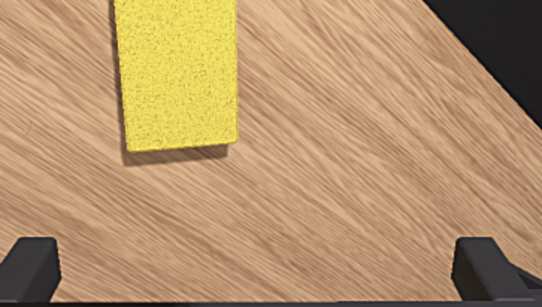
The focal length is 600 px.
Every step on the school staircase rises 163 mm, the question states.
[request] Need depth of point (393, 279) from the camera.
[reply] It's 515 mm away.
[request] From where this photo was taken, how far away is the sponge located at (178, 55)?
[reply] Depth: 361 mm.
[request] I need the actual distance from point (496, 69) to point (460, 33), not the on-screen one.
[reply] 138 mm
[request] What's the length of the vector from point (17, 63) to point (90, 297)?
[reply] Roughly 182 mm in a straight line.
